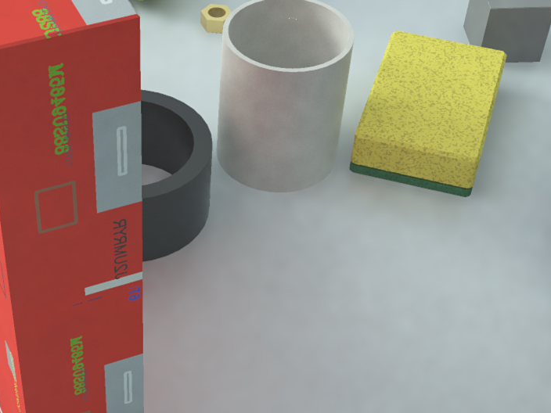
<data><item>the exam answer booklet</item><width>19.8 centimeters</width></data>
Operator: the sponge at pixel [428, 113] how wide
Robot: It measures about 7.3 centimeters.
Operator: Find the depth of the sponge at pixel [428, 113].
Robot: Looks like 71.1 centimeters.
